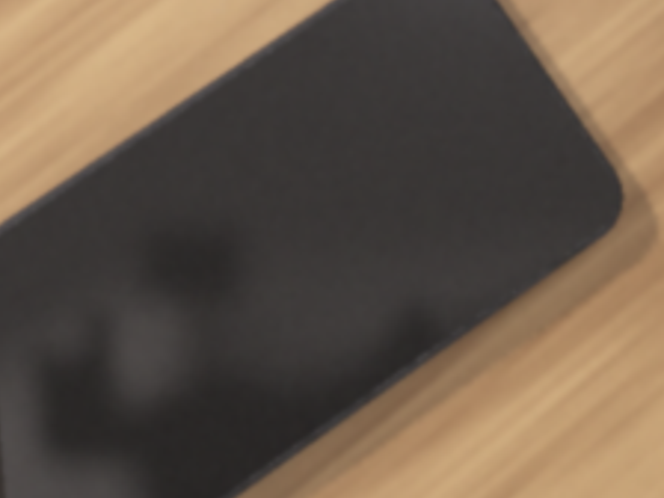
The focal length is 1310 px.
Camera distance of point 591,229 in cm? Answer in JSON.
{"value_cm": 26.7}
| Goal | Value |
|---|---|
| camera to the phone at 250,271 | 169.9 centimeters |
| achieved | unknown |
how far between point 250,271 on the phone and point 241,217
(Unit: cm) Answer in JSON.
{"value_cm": 1.1}
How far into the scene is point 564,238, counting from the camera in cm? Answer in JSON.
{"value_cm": 26.7}
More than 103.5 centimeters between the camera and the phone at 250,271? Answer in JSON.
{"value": false}
